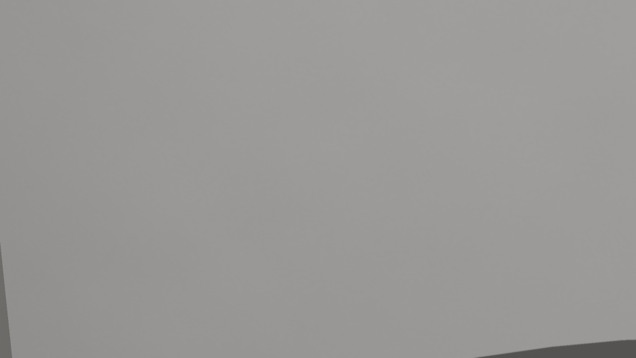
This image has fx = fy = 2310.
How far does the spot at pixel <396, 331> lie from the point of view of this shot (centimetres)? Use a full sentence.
Along the camera's viewing axis, the spot at pixel <396, 331> is 40.8 cm out.
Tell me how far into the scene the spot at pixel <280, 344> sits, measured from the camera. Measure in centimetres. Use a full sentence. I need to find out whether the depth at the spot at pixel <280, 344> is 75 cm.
The depth at the spot at pixel <280, 344> is 41.9 cm.
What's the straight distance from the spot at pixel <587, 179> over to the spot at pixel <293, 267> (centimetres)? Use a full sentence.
Measured point to point, the spot at pixel <587, 179> and the spot at pixel <293, 267> are 6 cm apart.
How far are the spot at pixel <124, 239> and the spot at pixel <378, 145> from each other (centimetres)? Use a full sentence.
In the real scene, the spot at pixel <124, 239> and the spot at pixel <378, 145> are separated by 5.7 cm, point to point.
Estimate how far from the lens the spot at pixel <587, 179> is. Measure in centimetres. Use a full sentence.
The distance from the camera to the spot at pixel <587, 179> is 37.5 cm.
